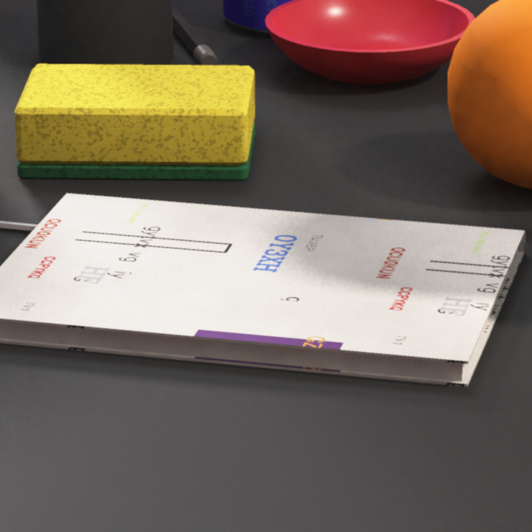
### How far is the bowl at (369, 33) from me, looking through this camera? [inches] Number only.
46.8

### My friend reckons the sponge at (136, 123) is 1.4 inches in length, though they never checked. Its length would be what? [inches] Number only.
3.7

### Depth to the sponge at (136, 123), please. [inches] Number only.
40.3

